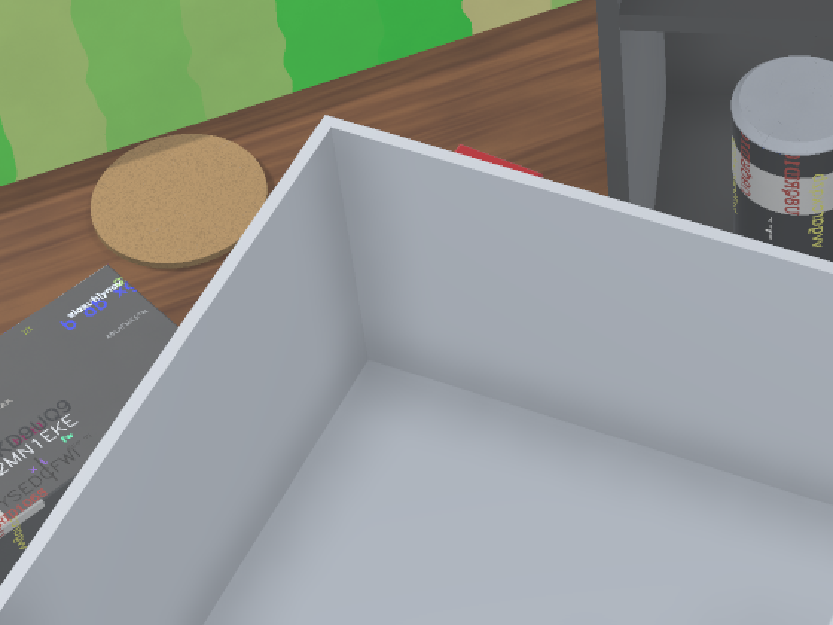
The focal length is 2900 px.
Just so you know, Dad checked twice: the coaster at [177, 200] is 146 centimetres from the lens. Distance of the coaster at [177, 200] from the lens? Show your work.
Distance ≈ 146.0 cm (your figure)
Answer: 146.0 cm
